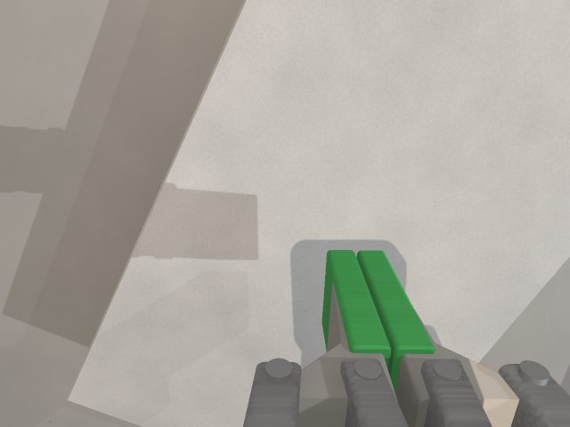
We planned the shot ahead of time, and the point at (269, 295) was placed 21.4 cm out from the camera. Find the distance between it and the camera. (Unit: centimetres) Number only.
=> 21.4
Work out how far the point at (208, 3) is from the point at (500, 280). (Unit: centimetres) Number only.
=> 22.7
